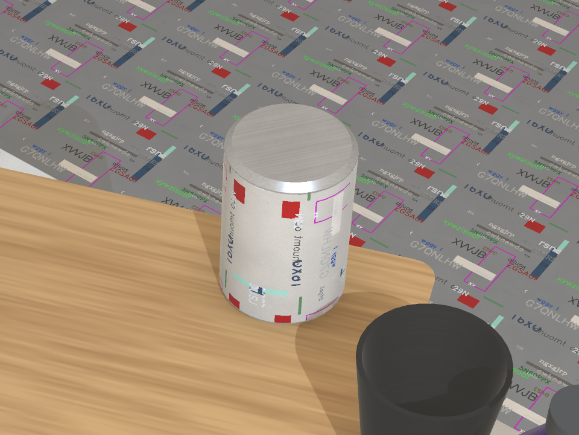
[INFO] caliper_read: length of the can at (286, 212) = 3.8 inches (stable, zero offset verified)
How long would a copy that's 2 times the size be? 7.6 inches.
